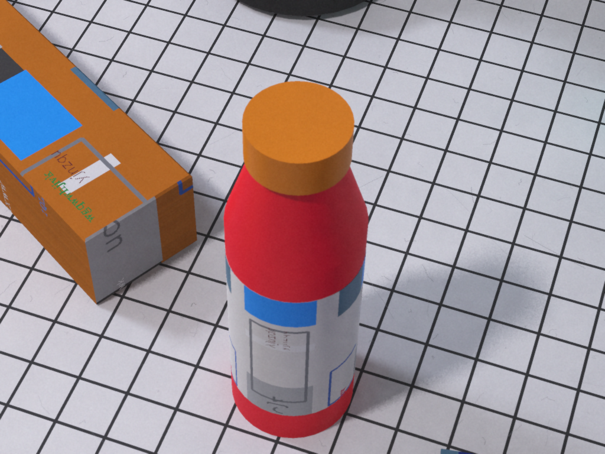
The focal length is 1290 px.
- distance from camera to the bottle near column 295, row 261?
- About 36 cm.
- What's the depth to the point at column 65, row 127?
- About 47 cm.
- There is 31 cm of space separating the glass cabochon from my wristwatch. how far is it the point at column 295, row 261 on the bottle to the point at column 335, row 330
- About 4.1 cm.
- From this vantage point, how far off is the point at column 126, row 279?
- About 47 cm.
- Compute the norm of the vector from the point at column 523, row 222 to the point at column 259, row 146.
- About 18.6 cm.
